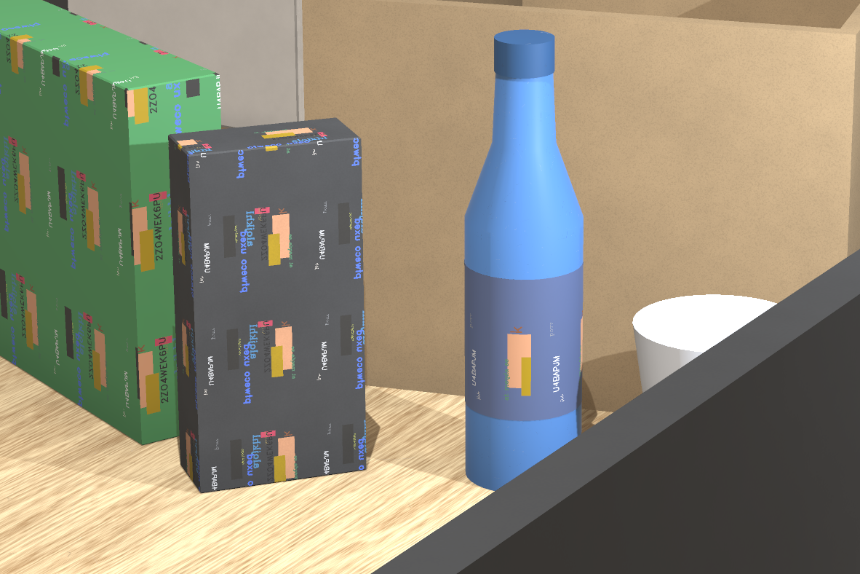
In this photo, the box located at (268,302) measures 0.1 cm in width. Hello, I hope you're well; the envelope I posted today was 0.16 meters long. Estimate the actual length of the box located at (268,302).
about 0.2 meters
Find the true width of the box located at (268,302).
I think there's been a mix-up: it looks like 0.1 meters, not 0.1 cm.
